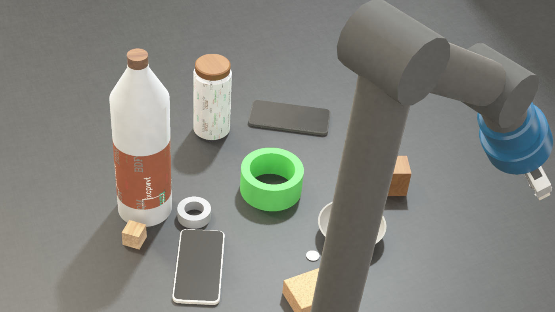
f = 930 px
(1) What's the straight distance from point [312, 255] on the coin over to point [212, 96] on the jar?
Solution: 0.33 m
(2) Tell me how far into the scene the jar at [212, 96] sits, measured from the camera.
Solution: 1.59 m
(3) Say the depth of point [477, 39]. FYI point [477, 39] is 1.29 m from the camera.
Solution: 1.29 m
